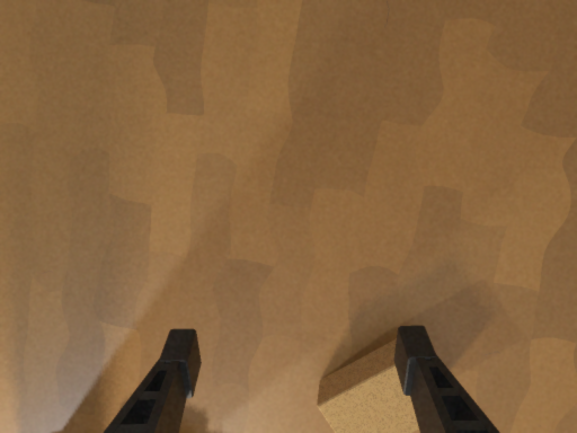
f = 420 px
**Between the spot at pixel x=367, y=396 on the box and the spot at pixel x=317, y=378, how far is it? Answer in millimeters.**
46 mm

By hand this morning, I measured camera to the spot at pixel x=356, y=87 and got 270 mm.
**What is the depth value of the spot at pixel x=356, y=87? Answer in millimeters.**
270 mm

